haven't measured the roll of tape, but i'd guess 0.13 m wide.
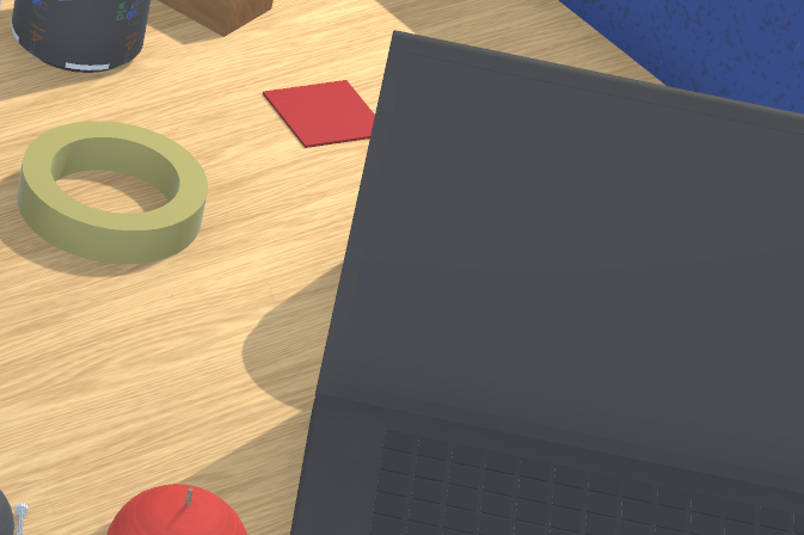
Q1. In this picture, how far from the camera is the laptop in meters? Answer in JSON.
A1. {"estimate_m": 2.09}

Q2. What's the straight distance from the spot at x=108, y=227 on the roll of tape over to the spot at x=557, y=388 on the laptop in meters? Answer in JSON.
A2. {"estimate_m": 0.28}

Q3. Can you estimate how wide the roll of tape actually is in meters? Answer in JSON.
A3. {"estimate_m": 0.11}

